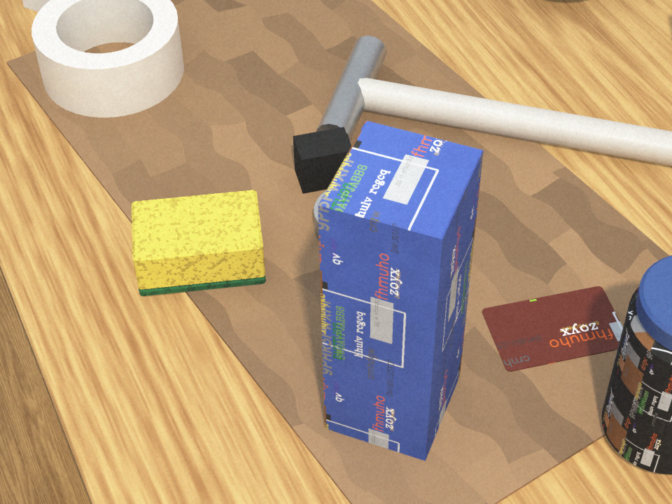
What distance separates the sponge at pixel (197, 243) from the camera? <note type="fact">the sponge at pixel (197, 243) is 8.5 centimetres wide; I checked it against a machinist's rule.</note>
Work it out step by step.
Real span ≈ 8.5 cm (your figure)
Edge pixels: (132, 249), (261, 236)
Span in the image = sqrt((261 - 132)^2 + (249 - 236)^2) = 130 px
Focal length ≈ 1230 px
Distance = focal length * real span / span in the image = 1230 * 8.5 / 130 = 80.4 cm
